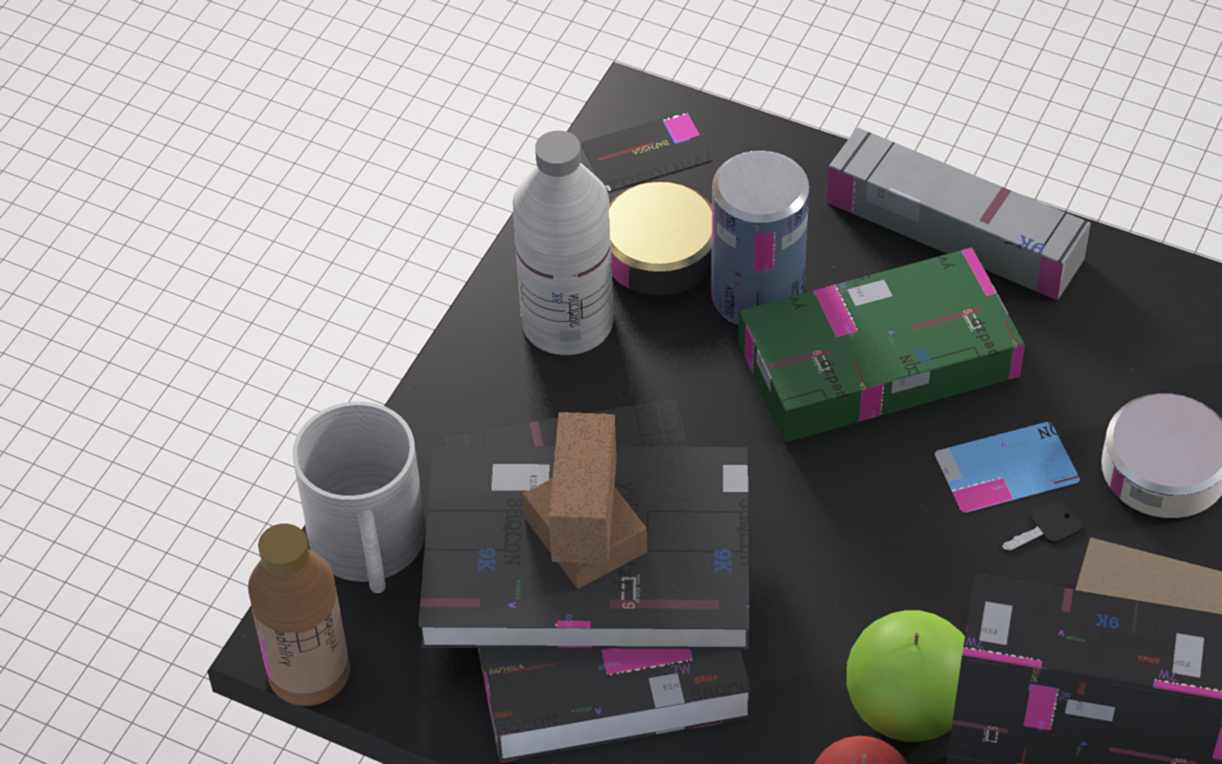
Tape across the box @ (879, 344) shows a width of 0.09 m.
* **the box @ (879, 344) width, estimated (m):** 0.09
